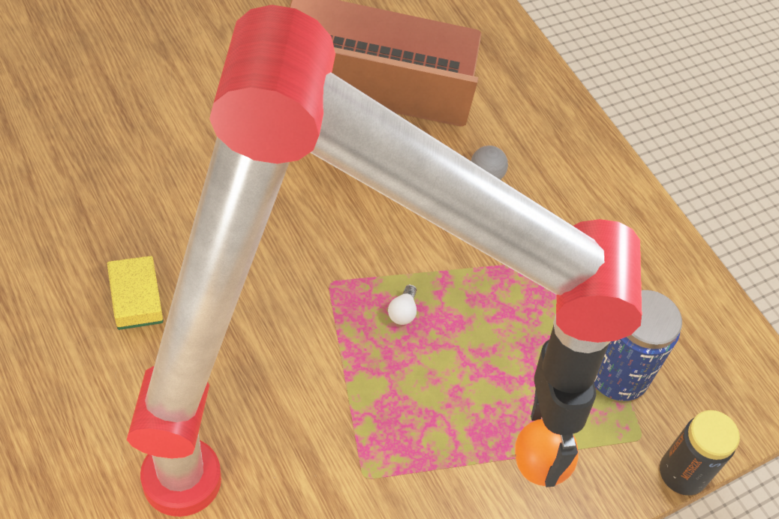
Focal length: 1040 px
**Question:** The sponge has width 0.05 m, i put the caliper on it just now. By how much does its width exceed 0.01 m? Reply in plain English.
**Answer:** It works out to 0.04 m.

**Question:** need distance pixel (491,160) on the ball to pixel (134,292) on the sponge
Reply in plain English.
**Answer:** Straight line: 0.47 m.

